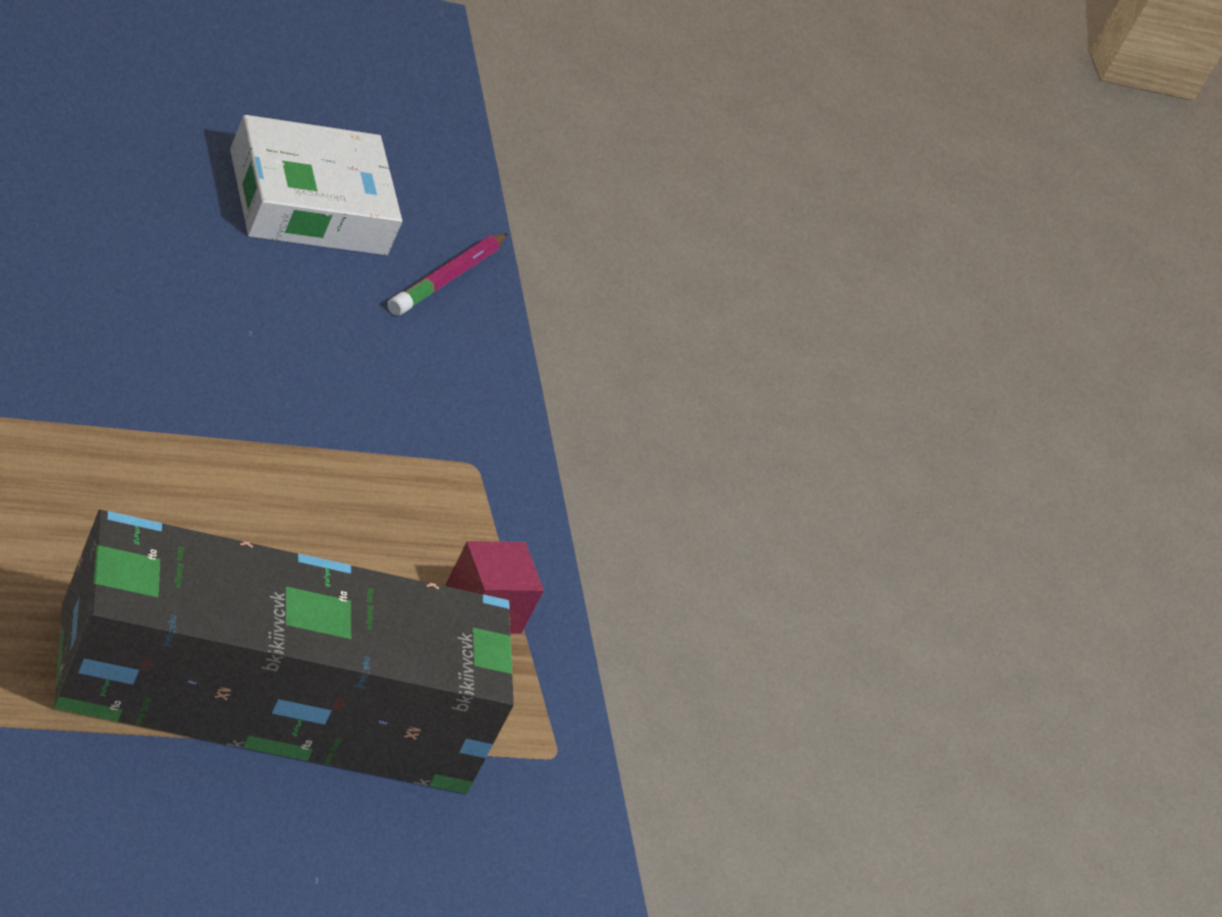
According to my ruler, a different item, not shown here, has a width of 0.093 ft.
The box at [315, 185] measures 0.3 ft across.
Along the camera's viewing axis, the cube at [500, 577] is 5.9 ft out.
